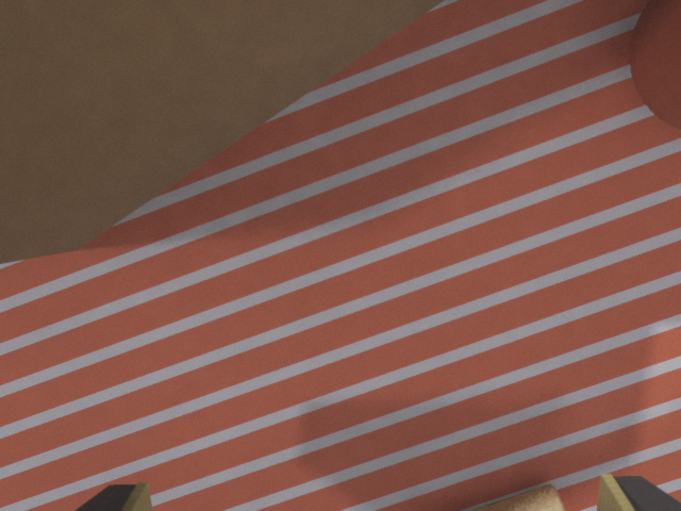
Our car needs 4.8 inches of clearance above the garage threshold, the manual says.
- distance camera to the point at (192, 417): 5.2 inches
